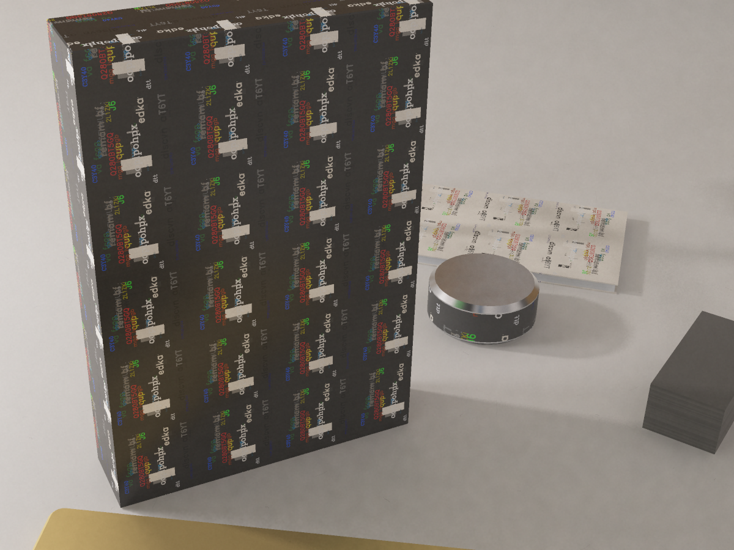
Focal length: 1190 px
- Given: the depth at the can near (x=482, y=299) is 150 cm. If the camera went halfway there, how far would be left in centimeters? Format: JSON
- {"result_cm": 75}
